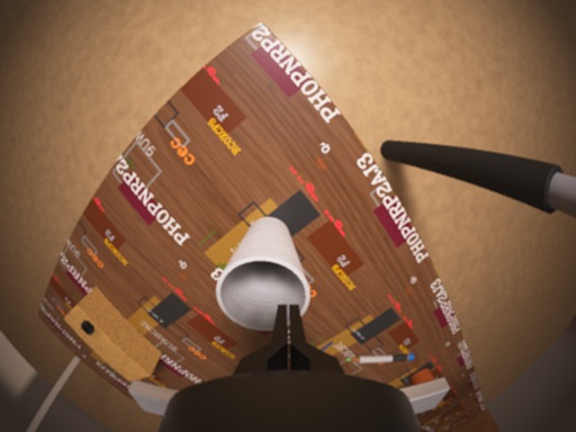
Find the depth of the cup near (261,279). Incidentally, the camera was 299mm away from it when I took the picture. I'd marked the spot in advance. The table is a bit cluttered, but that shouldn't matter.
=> 299mm
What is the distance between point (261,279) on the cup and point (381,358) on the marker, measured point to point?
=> Around 350mm
